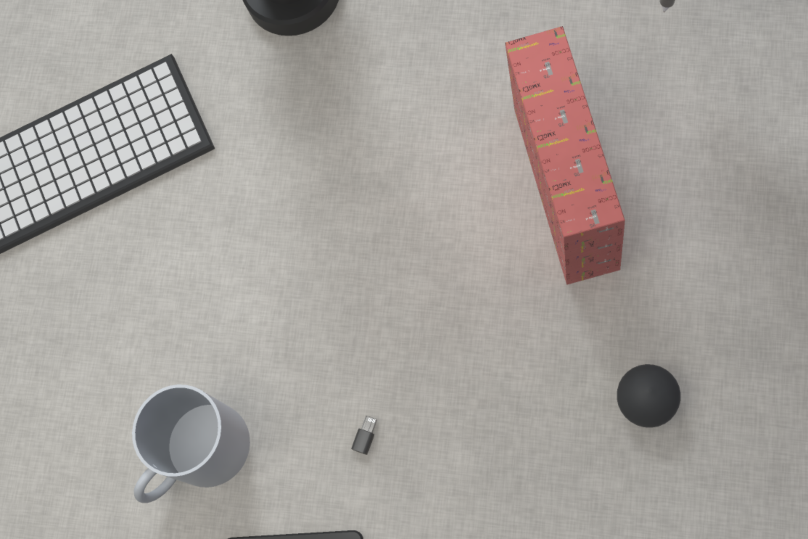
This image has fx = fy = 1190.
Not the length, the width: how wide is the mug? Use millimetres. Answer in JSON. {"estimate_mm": 114}
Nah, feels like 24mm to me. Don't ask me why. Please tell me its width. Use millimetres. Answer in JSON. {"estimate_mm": 114}
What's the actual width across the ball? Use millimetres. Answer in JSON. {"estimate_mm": 60}
